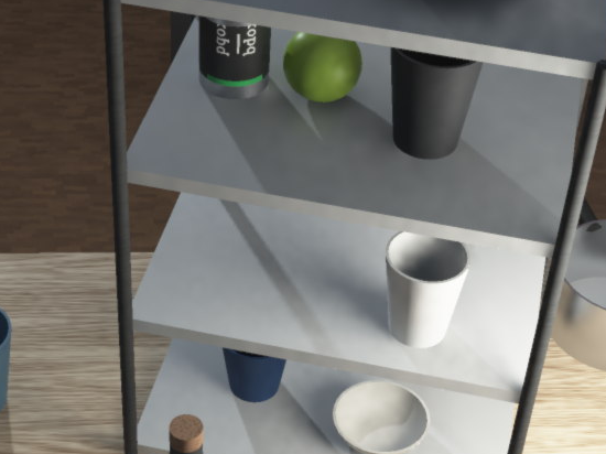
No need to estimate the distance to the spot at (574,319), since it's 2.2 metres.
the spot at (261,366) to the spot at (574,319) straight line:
0.5 metres.
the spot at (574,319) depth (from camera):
2.2 metres.
